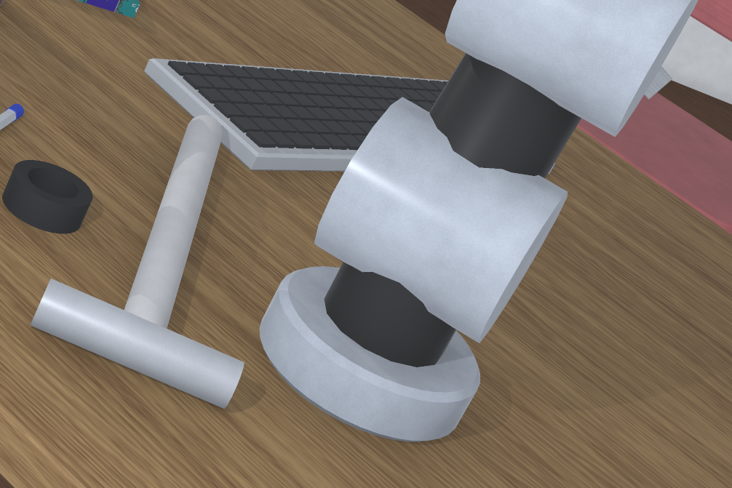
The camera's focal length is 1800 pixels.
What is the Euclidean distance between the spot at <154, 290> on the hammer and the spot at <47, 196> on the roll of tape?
My estimate is 4 inches.
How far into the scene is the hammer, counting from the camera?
38.2 inches, roughly.
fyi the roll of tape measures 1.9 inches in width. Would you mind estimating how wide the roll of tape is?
1.9 inches
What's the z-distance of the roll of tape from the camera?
The depth is 40.8 inches.
